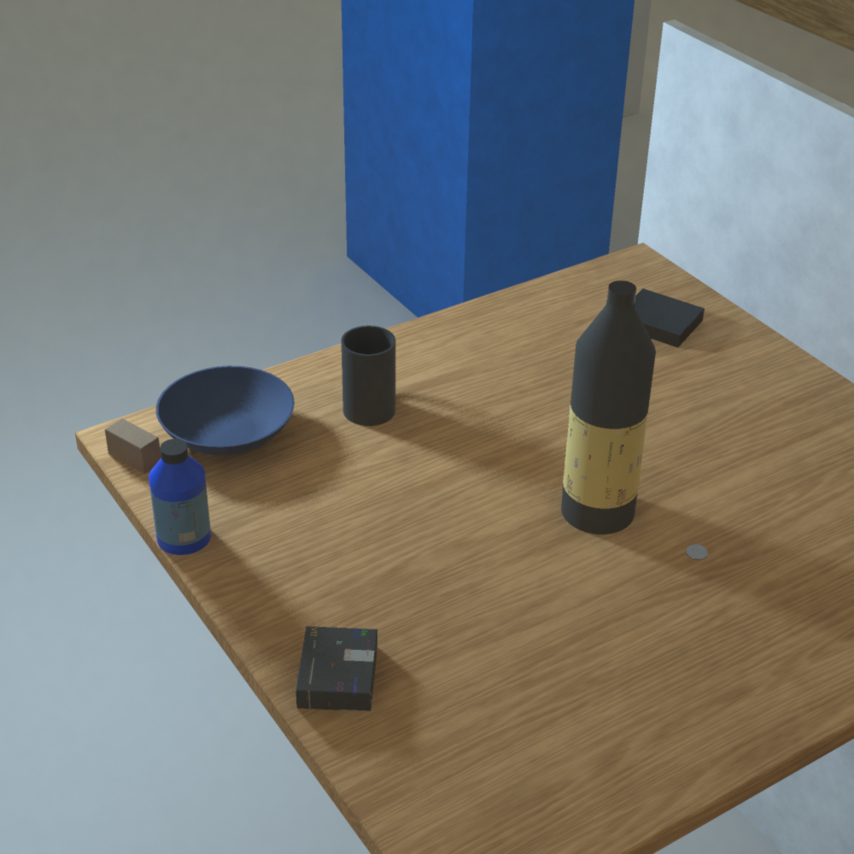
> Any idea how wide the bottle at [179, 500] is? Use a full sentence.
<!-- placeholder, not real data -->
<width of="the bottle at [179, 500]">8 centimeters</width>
The bottle at [179, 500] has a width of 6 centimeters.
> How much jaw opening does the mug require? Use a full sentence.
The width of the mug is 7 centimeters.
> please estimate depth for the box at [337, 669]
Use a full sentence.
The camera sees the box at [337, 669] at a depth of 149 centimeters.
